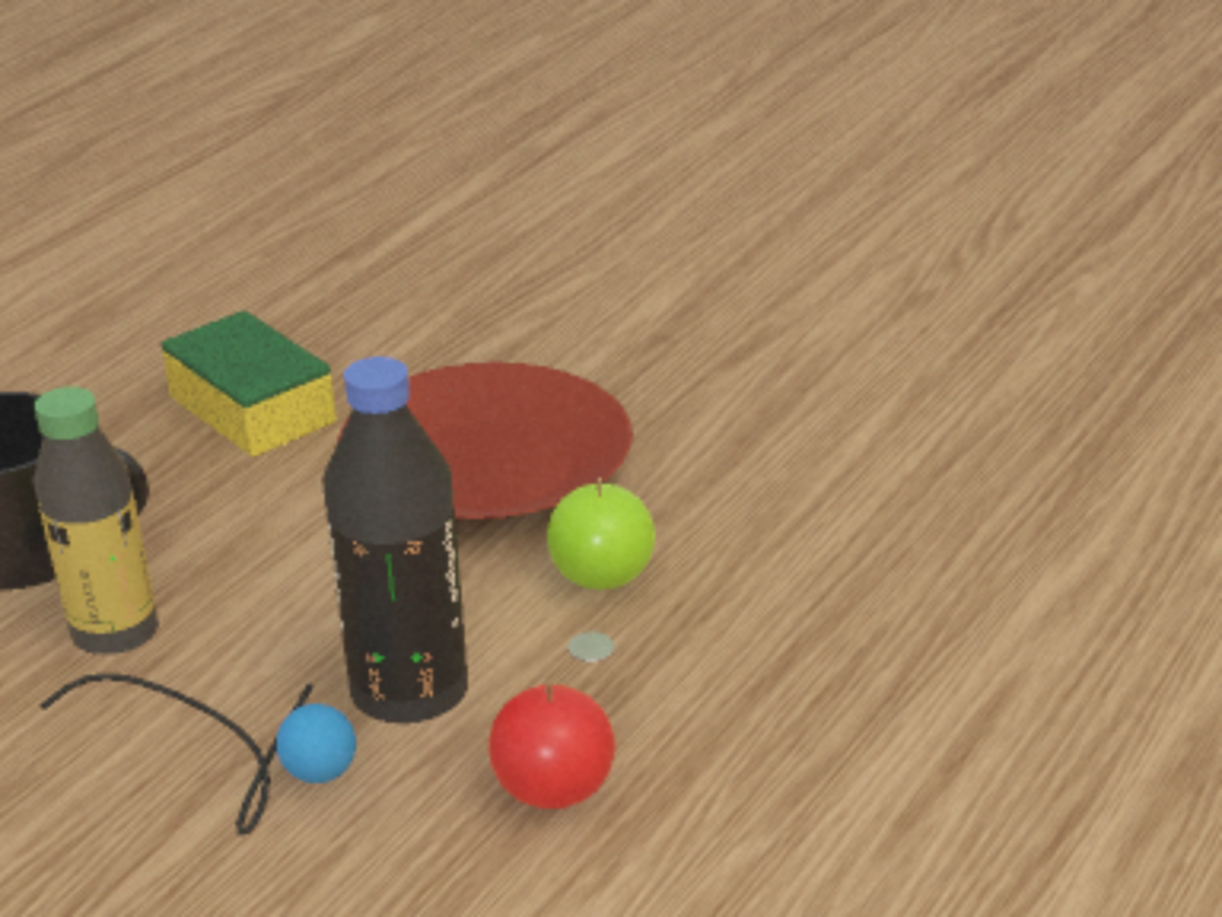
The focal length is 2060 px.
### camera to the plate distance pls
Approximately 50.5 inches.

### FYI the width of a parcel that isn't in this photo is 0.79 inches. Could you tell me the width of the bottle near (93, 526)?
1.9 inches

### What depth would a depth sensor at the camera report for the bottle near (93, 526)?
The bottle near (93, 526) sits about 42.1 inches away.

